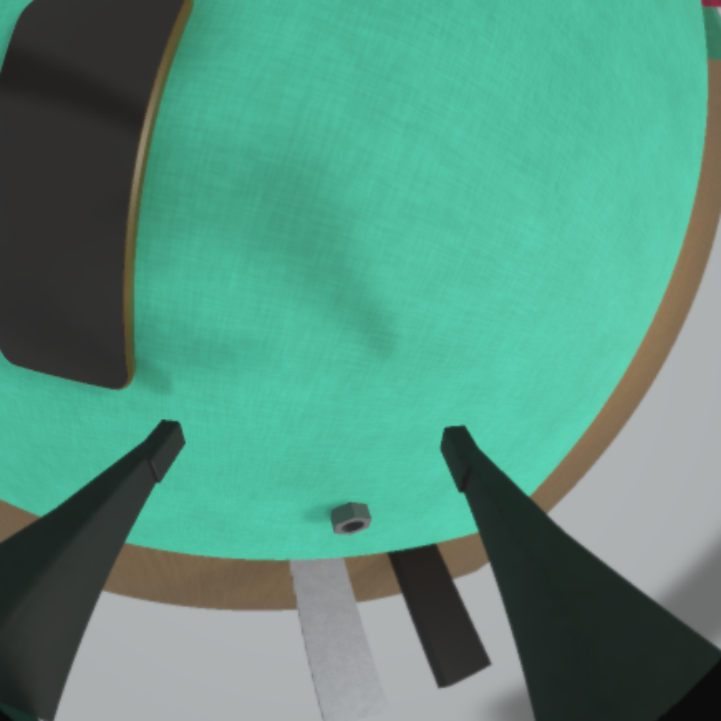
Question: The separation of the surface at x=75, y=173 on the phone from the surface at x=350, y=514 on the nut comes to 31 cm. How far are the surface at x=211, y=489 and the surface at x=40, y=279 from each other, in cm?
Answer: 19.4 centimetres

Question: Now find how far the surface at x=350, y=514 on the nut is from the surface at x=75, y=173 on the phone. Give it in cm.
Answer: That's given as 31 centimetres.

